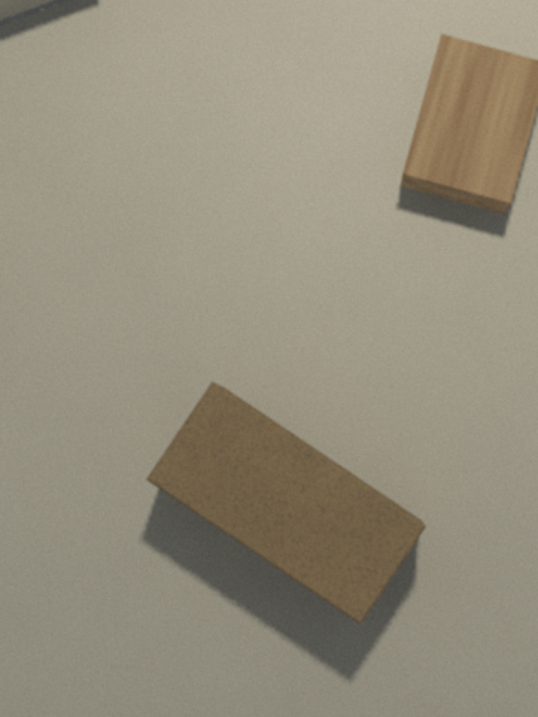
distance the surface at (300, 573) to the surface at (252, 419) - 5 cm
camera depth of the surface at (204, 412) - 39 cm
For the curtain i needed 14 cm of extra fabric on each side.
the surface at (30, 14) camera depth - 44 cm
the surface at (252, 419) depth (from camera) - 39 cm
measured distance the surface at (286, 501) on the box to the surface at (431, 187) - 12 cm
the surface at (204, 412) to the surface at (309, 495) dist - 4 cm
